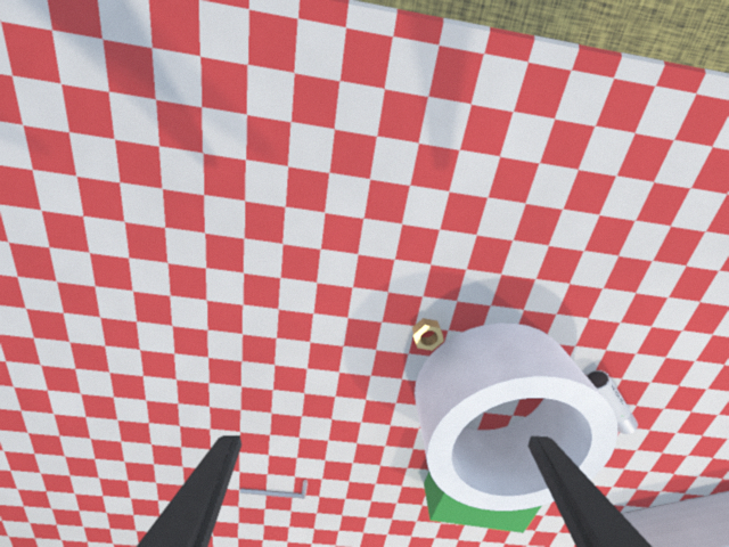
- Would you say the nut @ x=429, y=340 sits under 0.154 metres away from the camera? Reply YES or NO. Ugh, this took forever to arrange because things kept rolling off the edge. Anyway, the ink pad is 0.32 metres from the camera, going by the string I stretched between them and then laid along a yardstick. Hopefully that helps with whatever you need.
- NO
